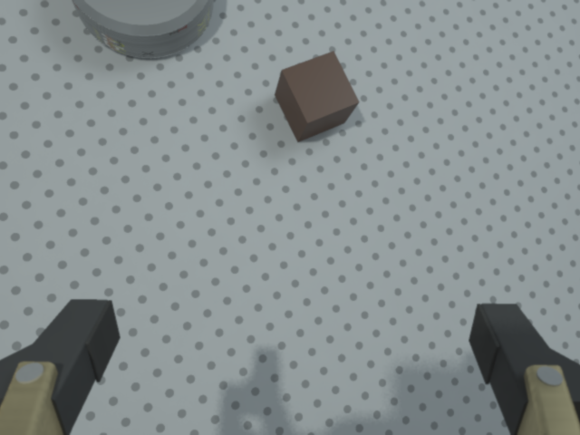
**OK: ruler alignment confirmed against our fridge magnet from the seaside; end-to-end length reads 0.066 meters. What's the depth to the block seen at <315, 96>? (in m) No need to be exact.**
0.3

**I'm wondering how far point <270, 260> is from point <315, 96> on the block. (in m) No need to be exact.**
0.1

